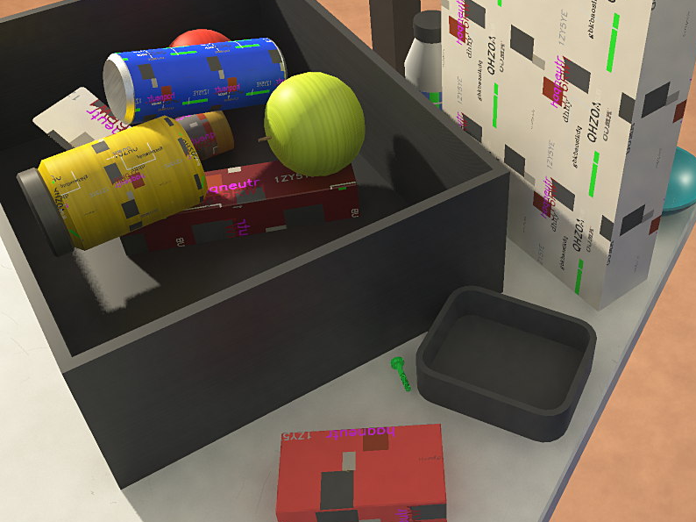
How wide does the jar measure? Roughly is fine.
7 centimeters
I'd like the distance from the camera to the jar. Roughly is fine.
62 centimeters
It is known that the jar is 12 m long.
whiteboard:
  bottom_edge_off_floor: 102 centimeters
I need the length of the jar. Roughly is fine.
That 12 m doesn't fit this picture. I'd estimate 12 centimeters.
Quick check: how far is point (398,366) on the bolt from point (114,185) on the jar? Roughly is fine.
24 centimeters
